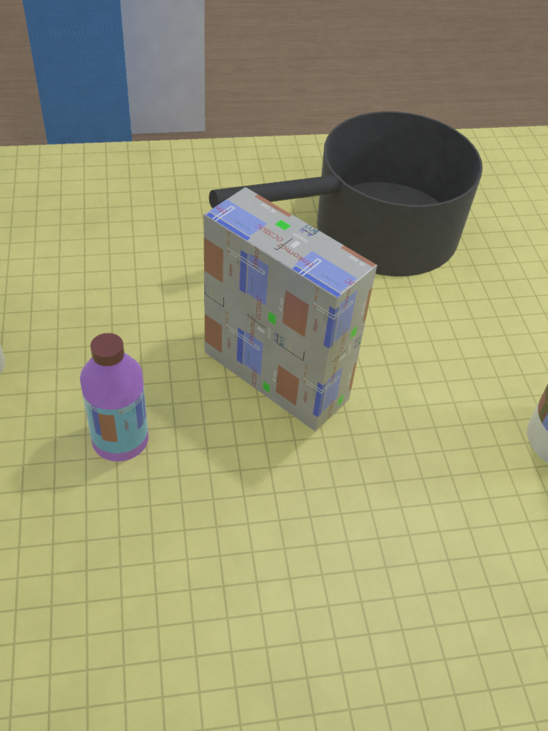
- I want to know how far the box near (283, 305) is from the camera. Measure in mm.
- 795mm
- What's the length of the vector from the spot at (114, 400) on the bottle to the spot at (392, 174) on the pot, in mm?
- 589mm
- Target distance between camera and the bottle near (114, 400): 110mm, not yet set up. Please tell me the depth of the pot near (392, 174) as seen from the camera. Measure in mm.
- 1166mm
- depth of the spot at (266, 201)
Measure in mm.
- 816mm
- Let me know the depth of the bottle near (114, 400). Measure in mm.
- 773mm
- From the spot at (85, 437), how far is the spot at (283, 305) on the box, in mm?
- 257mm
